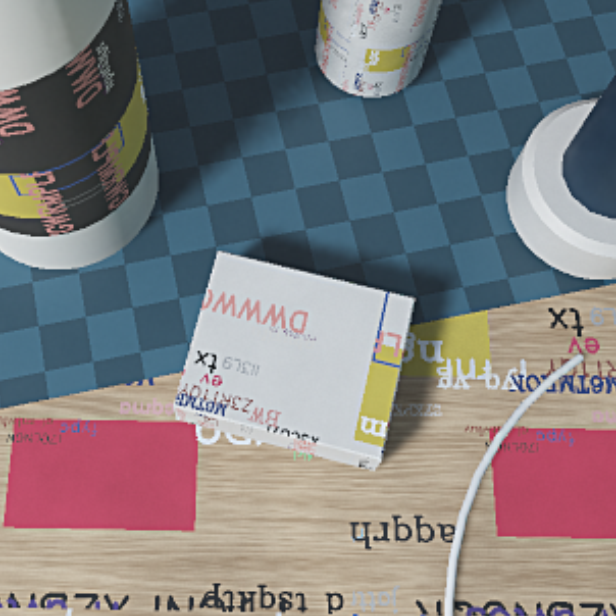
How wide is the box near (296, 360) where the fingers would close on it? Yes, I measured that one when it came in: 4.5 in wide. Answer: 4.5 in
